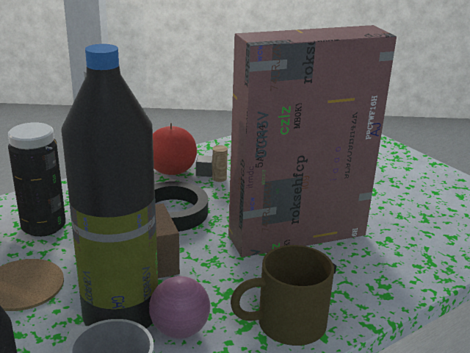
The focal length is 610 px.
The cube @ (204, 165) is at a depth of 100 centimetres.
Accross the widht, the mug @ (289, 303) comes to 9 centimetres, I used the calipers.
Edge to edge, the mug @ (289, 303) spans 9 centimetres.
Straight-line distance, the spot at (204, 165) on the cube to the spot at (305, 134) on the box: 29 centimetres.
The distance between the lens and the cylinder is 98 centimetres.
